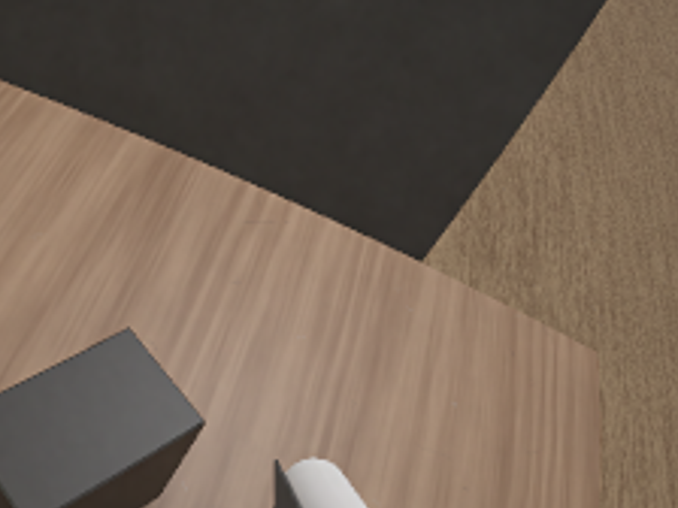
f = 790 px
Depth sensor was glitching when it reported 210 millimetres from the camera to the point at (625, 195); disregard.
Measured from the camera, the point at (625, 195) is 2022 millimetres away.
